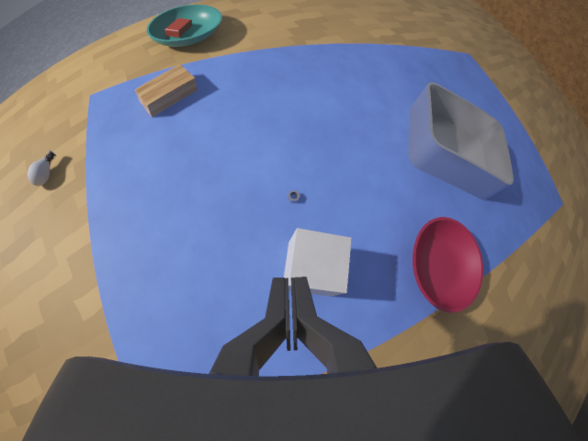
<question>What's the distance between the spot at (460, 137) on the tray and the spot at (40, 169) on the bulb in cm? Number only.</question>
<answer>50</answer>
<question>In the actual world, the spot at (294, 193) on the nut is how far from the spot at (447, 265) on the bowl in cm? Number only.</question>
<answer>17</answer>
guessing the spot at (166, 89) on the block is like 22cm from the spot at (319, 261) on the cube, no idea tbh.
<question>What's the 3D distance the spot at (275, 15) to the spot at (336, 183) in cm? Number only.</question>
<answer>31</answer>
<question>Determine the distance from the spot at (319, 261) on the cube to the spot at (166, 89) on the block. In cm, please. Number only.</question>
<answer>23</answer>
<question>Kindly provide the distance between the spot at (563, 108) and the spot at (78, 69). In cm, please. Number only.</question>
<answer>118</answer>
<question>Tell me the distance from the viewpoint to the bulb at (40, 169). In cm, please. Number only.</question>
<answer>19</answer>
